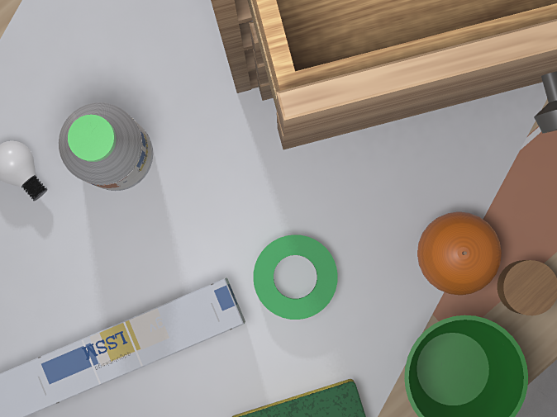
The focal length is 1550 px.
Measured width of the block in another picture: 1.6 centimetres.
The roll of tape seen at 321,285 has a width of 6.1 centimetres.
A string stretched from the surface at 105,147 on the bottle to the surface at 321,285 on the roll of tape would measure 21.5 centimetres.
